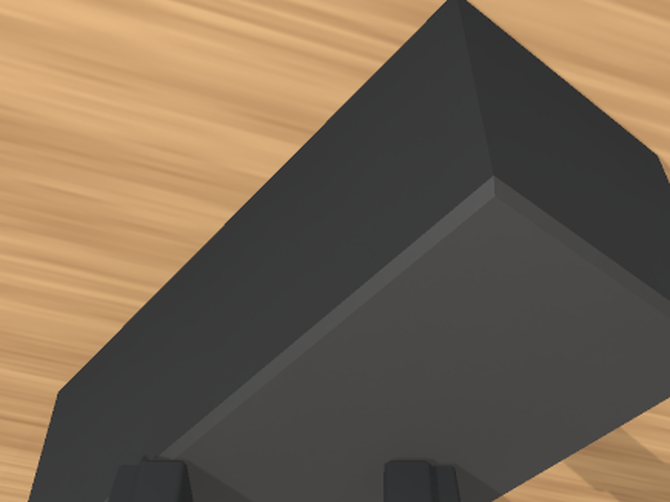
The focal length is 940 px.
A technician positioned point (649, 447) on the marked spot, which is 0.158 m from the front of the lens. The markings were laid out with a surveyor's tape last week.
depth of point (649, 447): 0.158 m
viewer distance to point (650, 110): 0.112 m
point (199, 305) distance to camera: 0.116 m
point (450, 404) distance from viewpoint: 0.096 m
